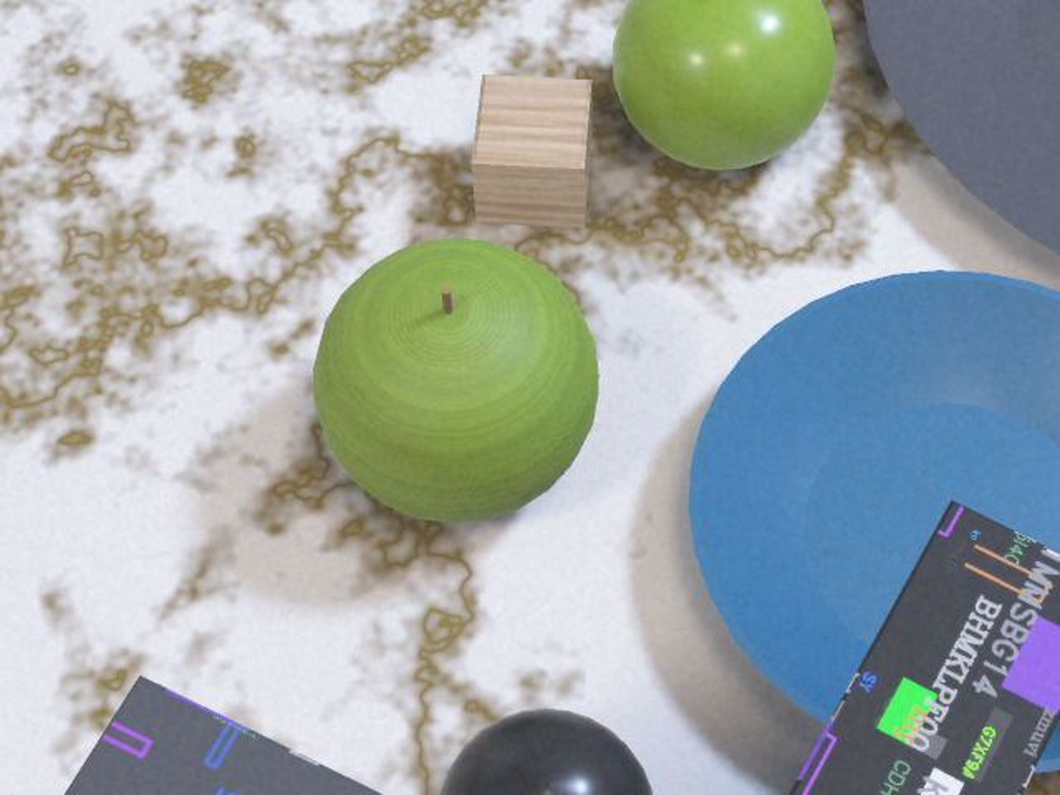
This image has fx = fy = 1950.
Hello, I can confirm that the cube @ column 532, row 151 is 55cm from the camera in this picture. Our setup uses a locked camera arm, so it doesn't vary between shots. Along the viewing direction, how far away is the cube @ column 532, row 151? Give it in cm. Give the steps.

Depth = 55.0 cm (as stated)
There's nothing to calculate: the depth is 55.0 cm.
